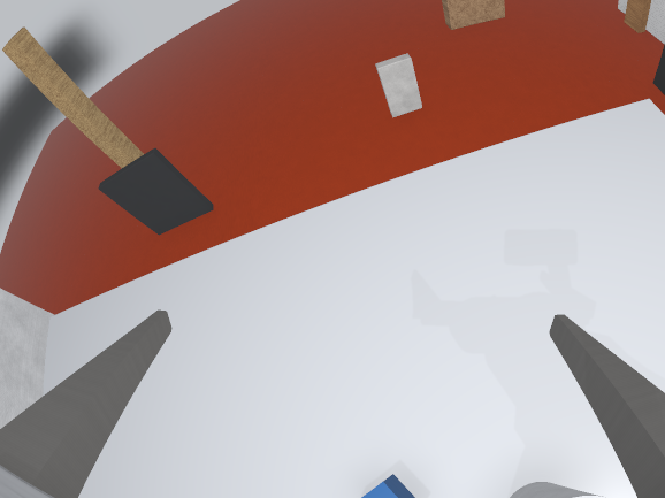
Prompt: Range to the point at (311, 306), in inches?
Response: About 12.8 inches.

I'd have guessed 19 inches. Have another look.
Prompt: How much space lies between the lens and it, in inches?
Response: The depth is 12.8 inches.

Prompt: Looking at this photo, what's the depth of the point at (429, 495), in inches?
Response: Looks like 8.6 inches.

